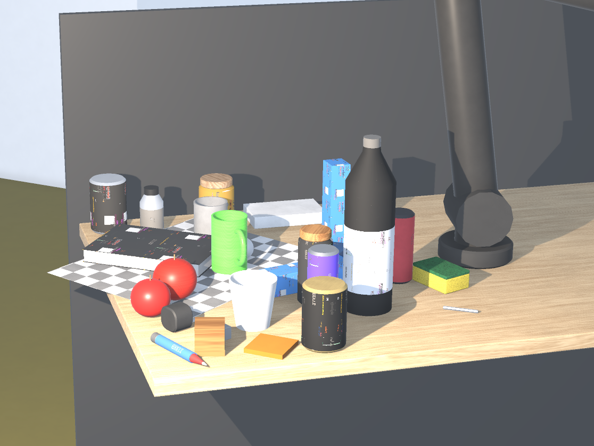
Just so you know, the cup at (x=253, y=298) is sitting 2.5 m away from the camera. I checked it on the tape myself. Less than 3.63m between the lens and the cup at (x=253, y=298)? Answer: Yes.
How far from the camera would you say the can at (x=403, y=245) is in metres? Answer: 2.73m.
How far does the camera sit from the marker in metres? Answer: 2.42m.
